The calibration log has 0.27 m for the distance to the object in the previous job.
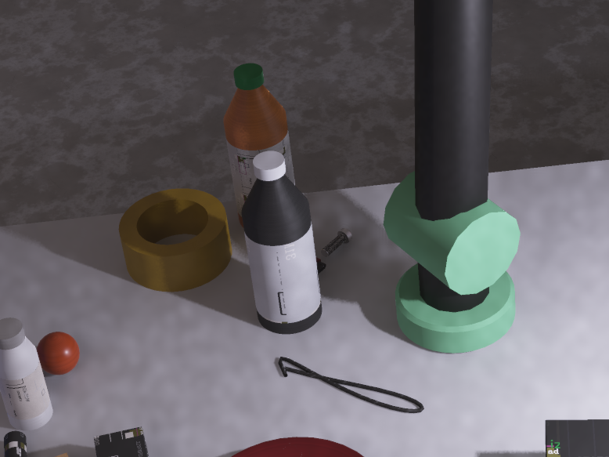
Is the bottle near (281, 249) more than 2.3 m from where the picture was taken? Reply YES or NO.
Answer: NO
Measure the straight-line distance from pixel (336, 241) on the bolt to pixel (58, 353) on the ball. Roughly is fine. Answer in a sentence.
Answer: The distance from pixel (336, 241) on the bolt to pixel (58, 353) on the ball is 0.3 m.
